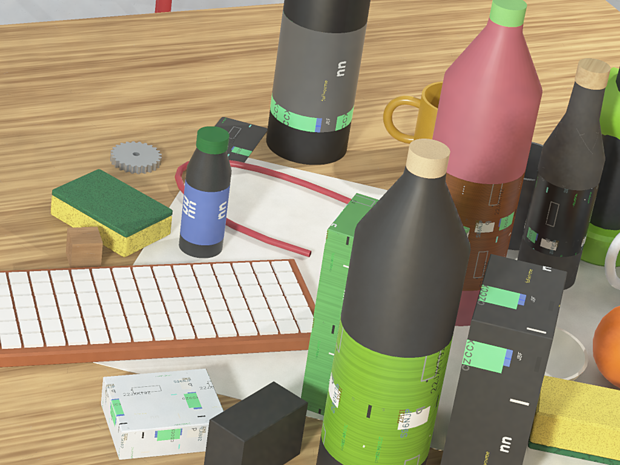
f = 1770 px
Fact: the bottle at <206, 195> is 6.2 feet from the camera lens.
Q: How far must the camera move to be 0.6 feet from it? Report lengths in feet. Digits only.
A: 5.6
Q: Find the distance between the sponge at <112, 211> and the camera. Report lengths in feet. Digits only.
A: 6.3
